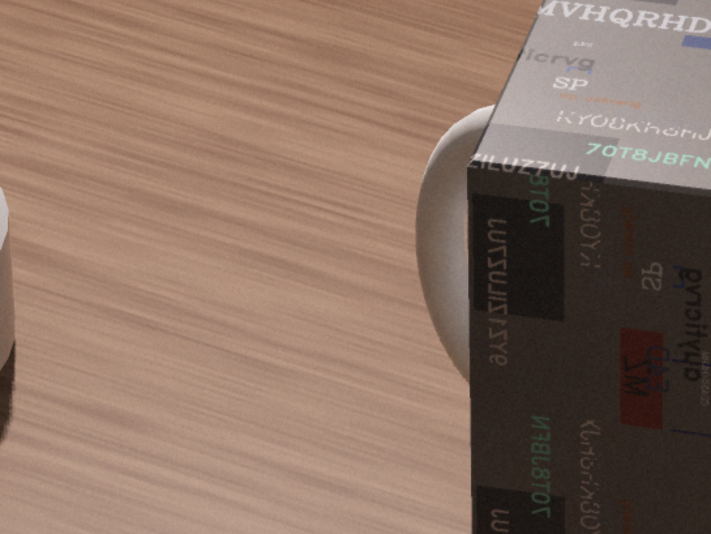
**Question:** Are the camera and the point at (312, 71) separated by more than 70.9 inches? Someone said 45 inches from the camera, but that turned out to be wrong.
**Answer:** nope

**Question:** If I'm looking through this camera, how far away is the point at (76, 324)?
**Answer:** about 48.8 inches

